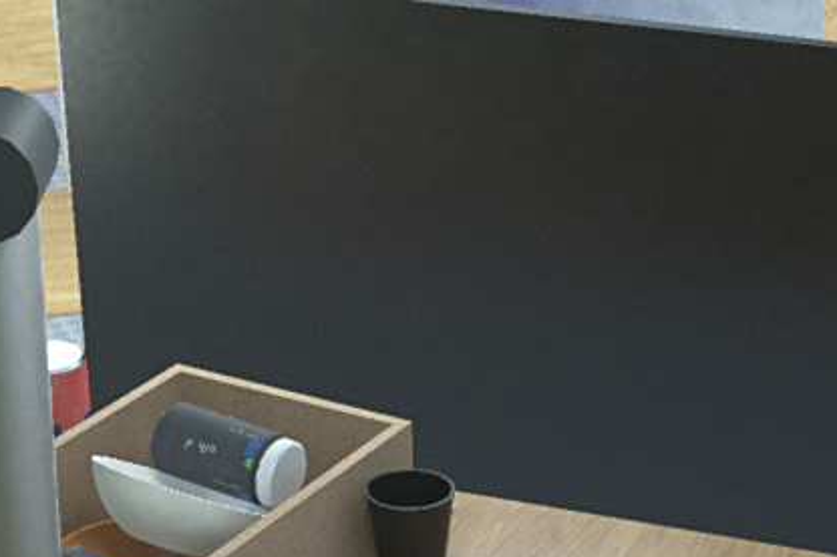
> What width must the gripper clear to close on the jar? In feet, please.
Approx. 0.2 feet
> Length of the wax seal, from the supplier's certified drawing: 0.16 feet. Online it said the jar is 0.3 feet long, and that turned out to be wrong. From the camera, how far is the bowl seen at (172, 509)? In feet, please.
Approx. 7.4 feet
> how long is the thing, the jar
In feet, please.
Approx. 0.5 feet
